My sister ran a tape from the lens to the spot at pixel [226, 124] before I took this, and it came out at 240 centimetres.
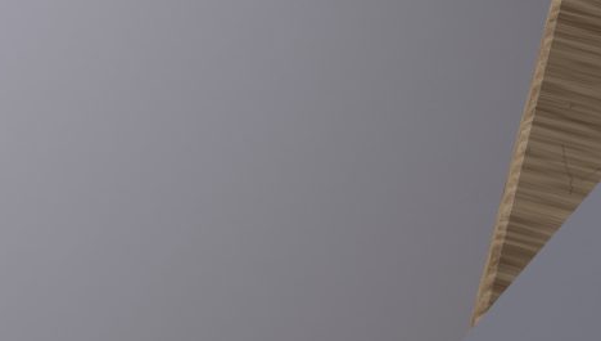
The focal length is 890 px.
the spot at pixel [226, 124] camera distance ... 240 centimetres
